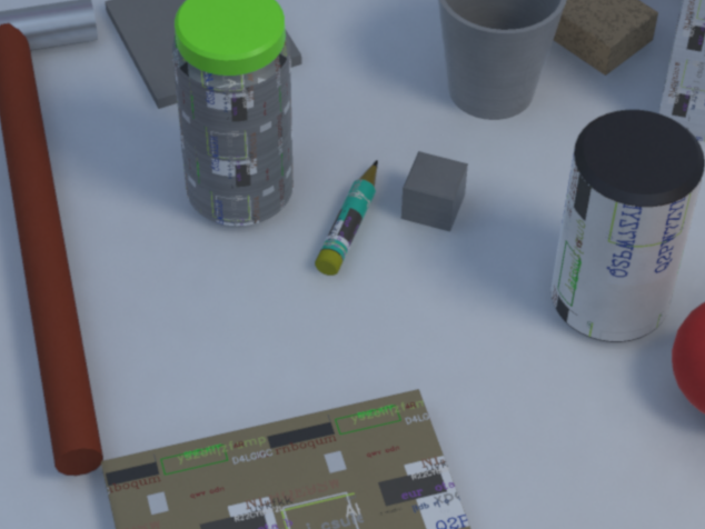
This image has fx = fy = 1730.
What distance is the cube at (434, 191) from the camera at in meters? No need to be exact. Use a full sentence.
Measured from the camera, the cube at (434, 191) is 0.97 meters away.
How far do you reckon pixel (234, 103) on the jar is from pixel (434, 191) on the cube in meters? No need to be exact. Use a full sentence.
The 3D distance between pixel (234, 103) on the jar and pixel (434, 191) on the cube comes to 0.13 meters.
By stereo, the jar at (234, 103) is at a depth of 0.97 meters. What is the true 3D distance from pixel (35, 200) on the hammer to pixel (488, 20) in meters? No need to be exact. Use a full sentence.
From pixel (35, 200) on the hammer to pixel (488, 20) it is 0.32 meters.
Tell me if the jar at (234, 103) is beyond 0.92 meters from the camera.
yes
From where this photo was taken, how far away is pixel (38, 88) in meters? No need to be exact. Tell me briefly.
Pixel (38, 88) is at a depth of 1.13 meters.
